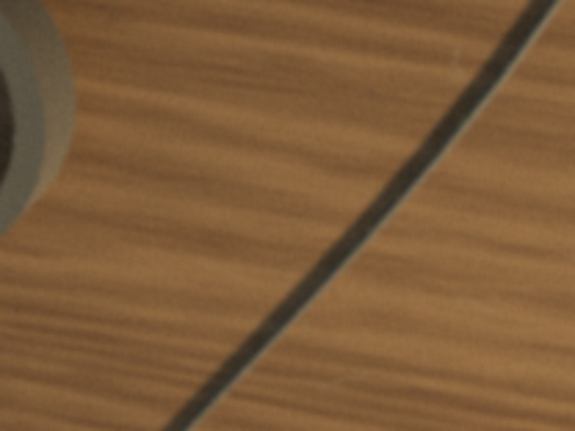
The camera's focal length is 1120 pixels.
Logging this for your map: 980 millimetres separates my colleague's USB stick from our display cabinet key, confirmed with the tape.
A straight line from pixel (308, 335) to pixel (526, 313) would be 66 millimetres long.
